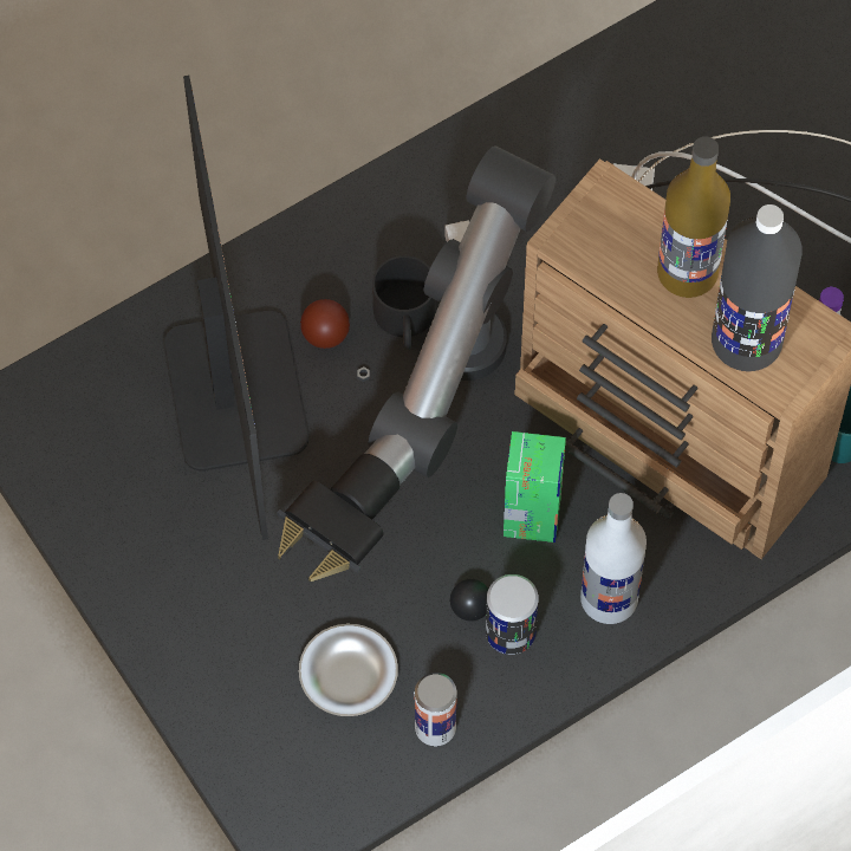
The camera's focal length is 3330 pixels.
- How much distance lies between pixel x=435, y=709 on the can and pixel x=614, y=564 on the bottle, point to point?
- That's roughly 0.29 metres.
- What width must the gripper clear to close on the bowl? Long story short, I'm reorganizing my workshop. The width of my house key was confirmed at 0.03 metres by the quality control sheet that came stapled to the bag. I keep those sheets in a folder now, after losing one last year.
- Something like 0.13 metres.
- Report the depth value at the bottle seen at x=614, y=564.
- That's 4.2 metres.
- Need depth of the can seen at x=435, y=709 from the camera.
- Its depth is about 4.17 metres.
